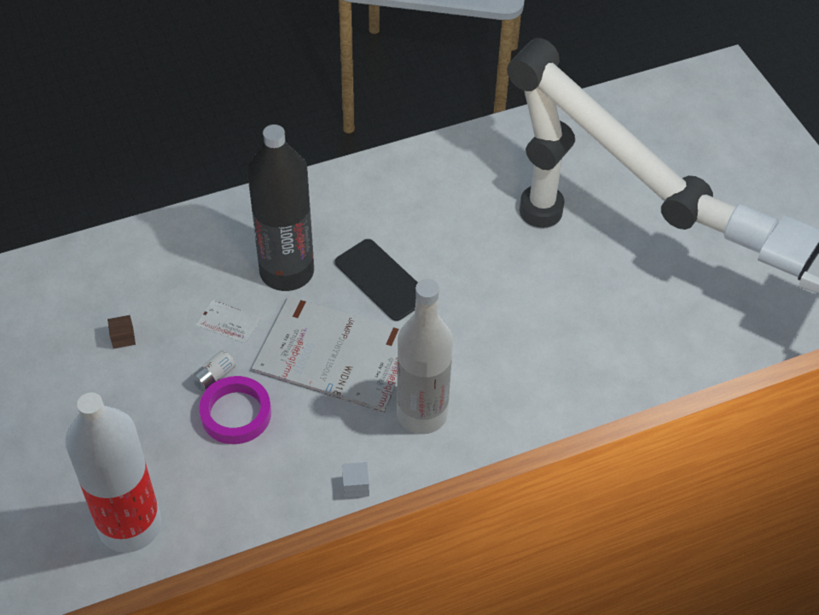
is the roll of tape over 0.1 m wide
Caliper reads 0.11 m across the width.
yes

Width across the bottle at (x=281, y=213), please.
0.09 m wide.

